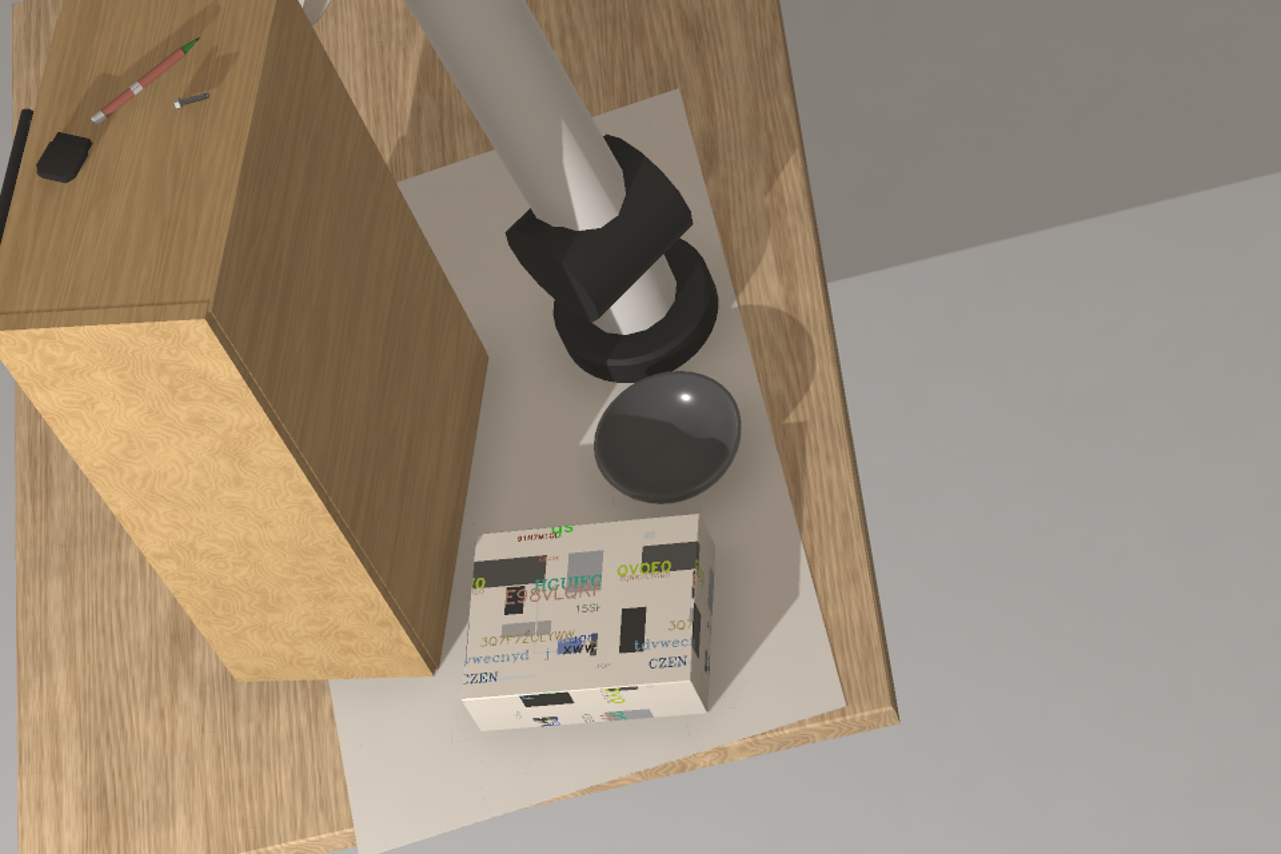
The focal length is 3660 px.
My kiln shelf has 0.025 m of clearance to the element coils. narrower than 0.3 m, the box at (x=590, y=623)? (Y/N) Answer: Y.
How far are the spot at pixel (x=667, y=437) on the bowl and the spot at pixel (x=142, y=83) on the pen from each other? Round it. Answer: About 0.6 m.
